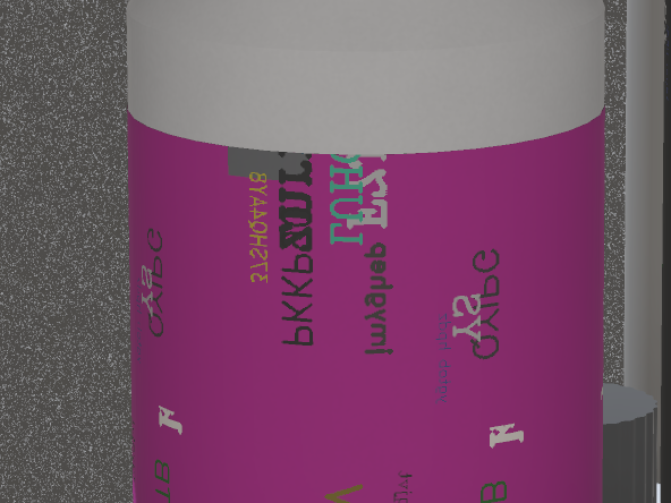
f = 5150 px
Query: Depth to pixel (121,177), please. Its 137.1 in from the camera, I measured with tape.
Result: 137.1 in
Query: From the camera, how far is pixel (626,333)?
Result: 32.8 in
